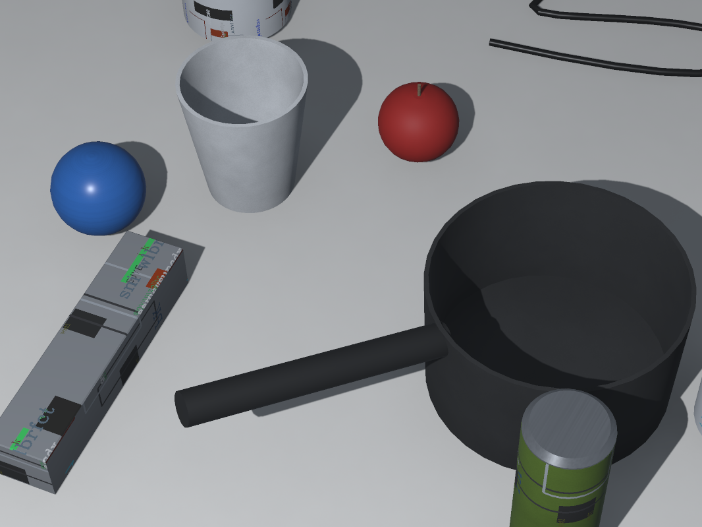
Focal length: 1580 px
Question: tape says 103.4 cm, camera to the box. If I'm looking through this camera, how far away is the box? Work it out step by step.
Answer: Depth = 103.4 cm (given)
There's nothing to calculate: the depth is 103.4 cm.
